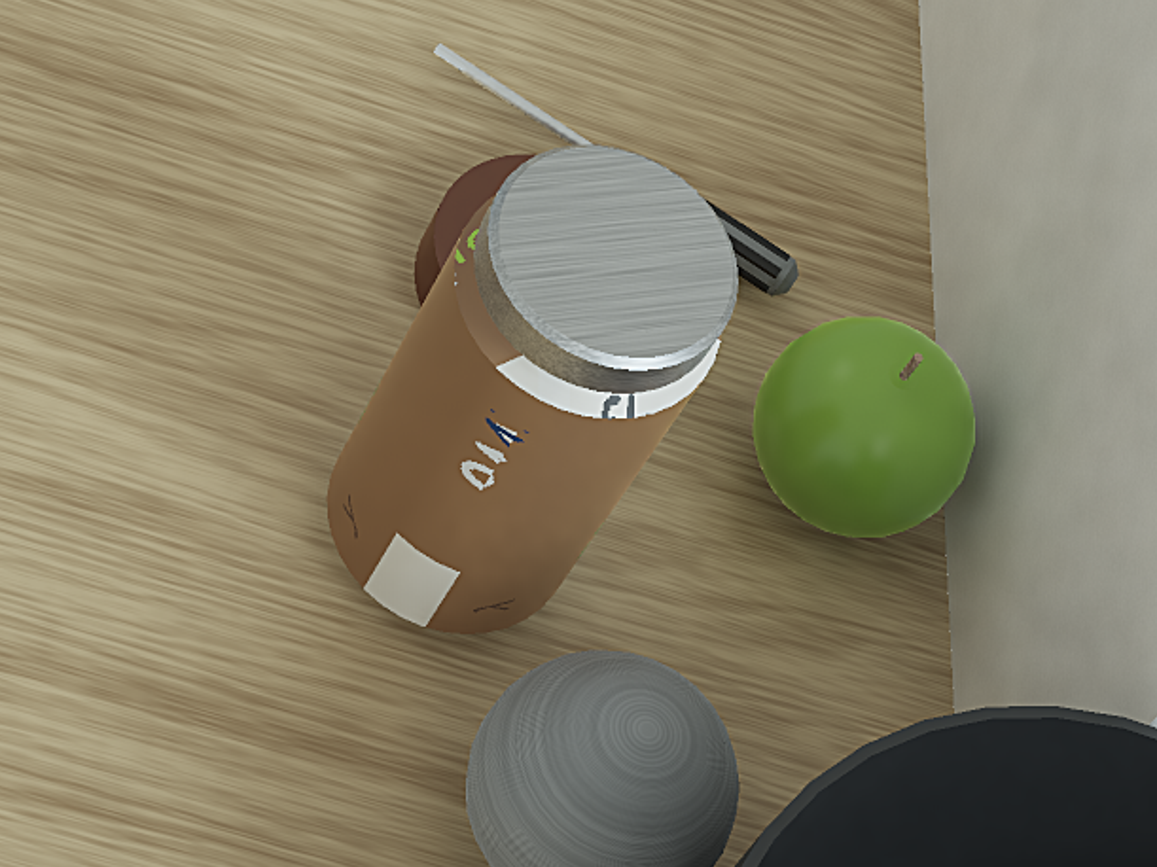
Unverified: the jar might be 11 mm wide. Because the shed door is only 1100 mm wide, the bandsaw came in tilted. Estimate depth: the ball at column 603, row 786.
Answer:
850 mm
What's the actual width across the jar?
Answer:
64 mm
